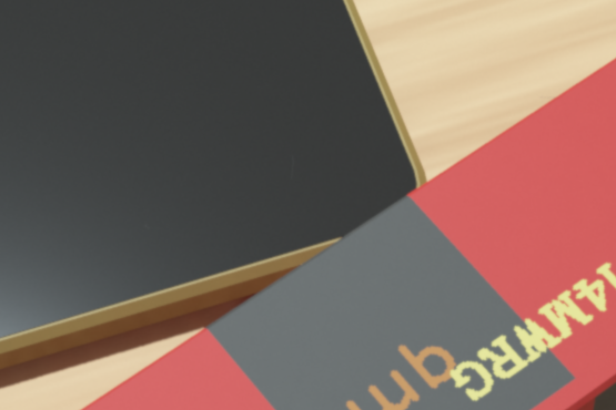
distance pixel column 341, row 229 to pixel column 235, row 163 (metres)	0.023
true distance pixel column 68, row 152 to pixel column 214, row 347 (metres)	0.069
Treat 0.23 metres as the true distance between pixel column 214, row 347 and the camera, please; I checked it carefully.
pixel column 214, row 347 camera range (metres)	0.23
